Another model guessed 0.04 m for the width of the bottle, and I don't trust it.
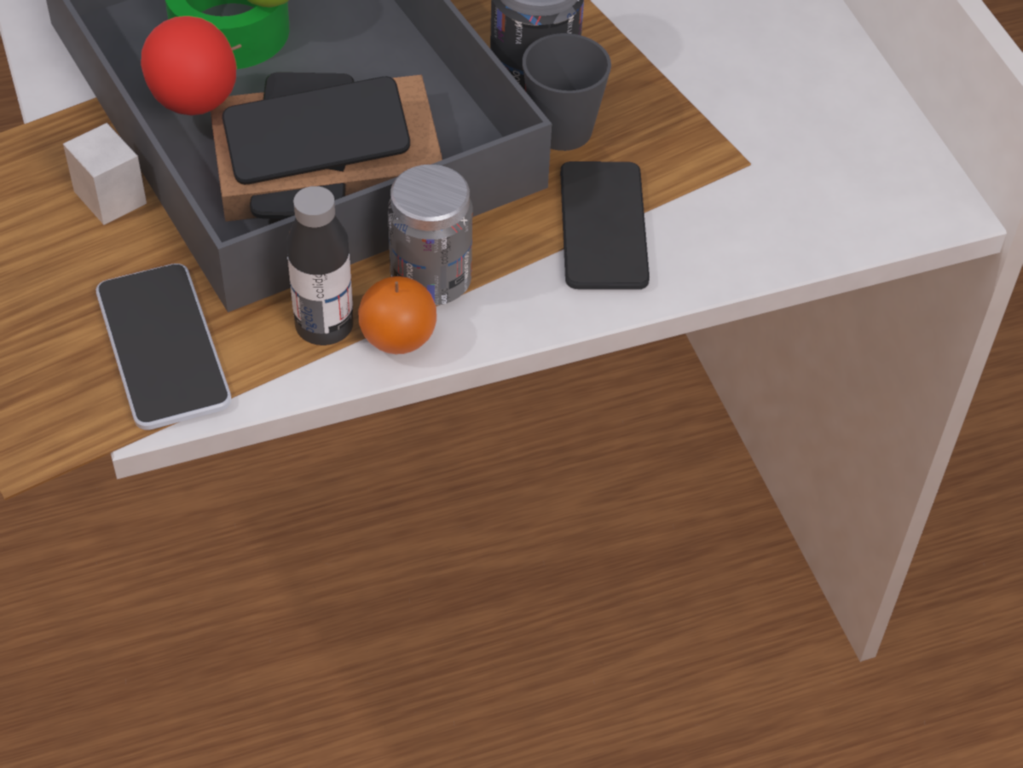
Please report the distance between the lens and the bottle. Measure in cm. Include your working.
Actual size ≈ 4.5 cm
Opposite edges: (289, 268), (348, 263)
Apparent size = √((348 − 289)² + (268 − 263)²) = 59 px
Focal length ≈ 1780 px
Distance = focal length × actual size ÷ apparent size = 1780 × 4.5 ÷ 59 = 135.8 cm
